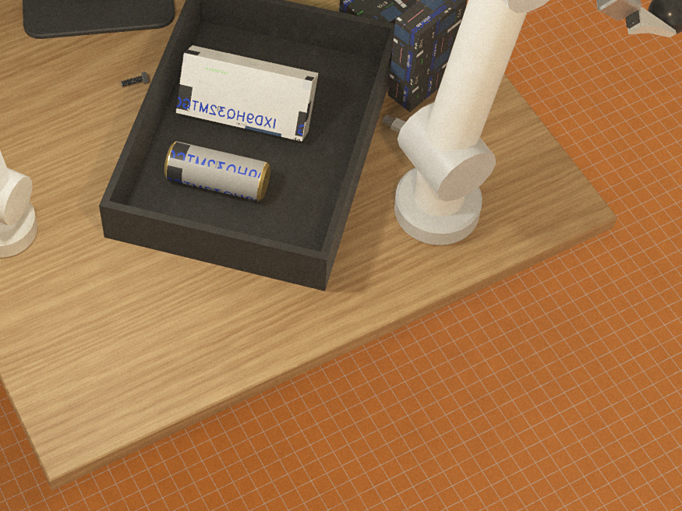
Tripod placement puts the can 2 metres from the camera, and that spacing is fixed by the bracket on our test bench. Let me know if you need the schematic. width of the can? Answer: 0.05 metres wide.
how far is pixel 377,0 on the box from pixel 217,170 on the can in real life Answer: Straight line: 0.39 metres.
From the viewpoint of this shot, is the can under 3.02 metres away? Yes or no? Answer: yes
